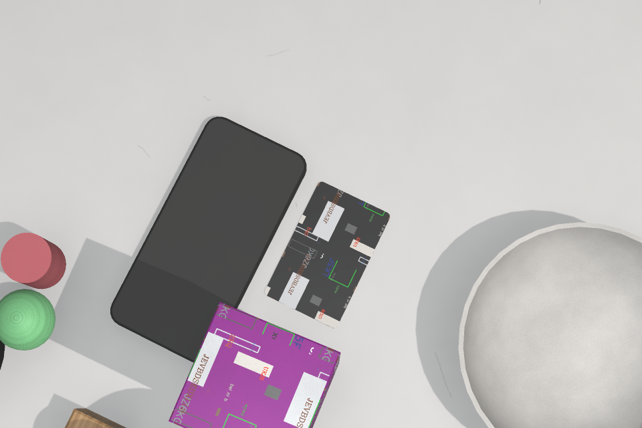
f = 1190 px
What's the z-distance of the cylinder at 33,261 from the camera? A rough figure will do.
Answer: 76 cm
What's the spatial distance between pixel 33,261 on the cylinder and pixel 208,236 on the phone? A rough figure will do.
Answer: 11 cm
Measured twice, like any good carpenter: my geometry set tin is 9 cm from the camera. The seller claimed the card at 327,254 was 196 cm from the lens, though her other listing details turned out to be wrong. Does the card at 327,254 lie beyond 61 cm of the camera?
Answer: yes
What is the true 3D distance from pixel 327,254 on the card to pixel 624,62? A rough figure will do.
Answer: 24 cm
